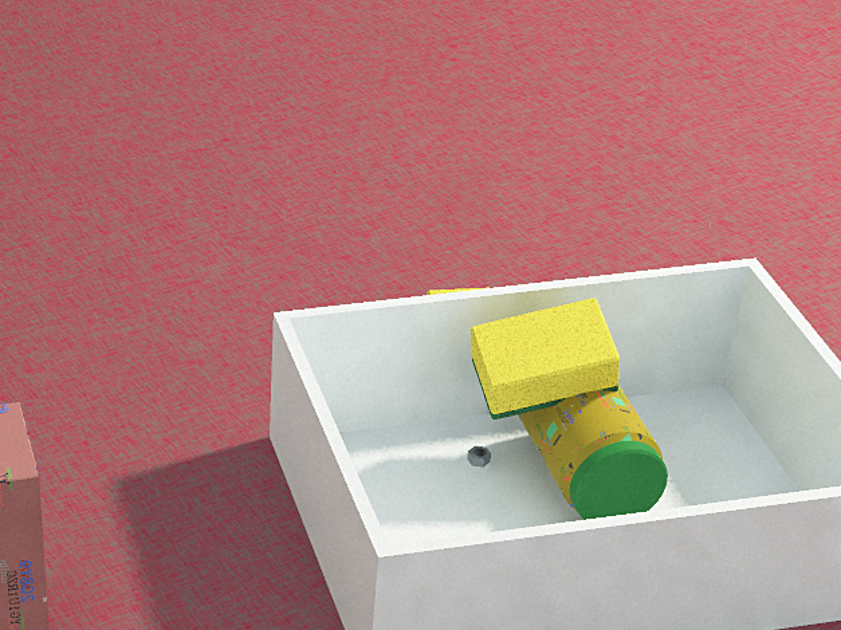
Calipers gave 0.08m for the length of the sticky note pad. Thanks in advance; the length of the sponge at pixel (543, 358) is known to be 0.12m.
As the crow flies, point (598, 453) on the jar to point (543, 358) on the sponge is 0.1m.
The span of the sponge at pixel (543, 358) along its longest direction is 0.12m.
